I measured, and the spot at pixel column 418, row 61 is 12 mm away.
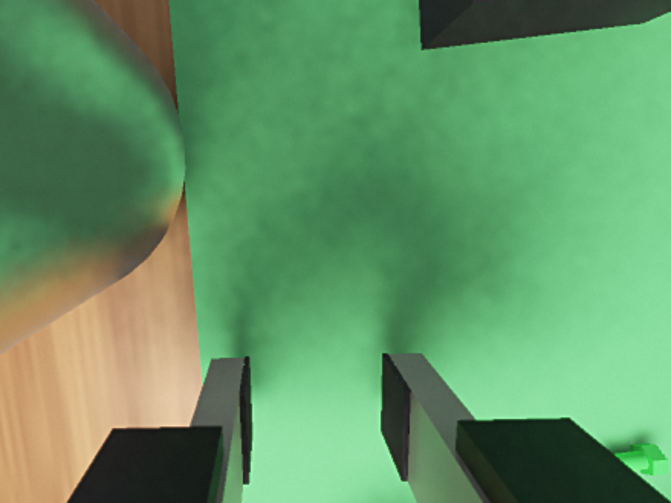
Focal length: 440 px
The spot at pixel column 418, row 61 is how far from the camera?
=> That 12 mm doesn't fit this picture. I'd estimate 11.9 centimetres.
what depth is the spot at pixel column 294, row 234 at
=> 12.1 centimetres
